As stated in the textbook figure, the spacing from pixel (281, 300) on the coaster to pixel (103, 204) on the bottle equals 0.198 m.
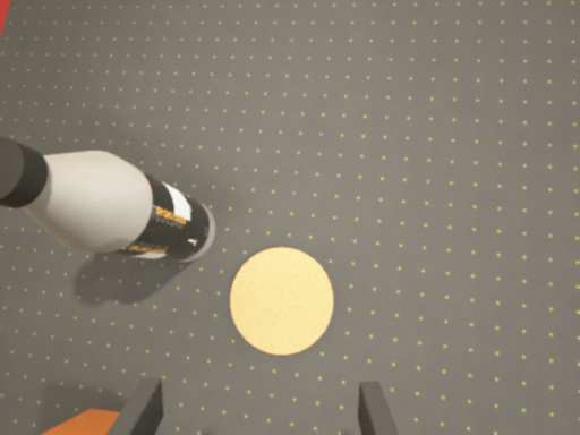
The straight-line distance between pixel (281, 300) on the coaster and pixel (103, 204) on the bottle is 0.198 m.
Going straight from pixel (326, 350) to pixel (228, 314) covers 0.107 m.
